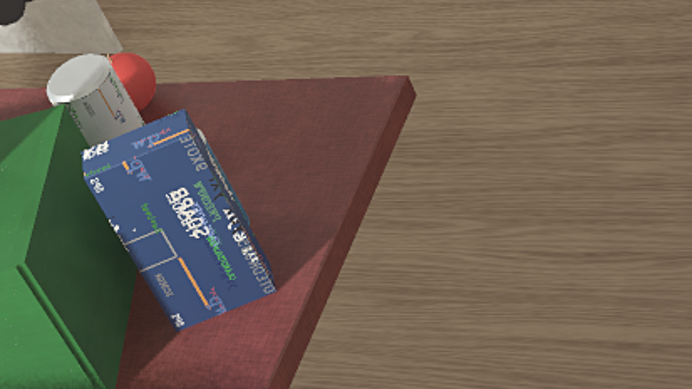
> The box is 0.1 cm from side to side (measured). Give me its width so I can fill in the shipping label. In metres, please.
About 0.1 m, going by the photo. Is 0.1 cm a typo?
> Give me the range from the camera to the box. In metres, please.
It's about 1.53 m away.
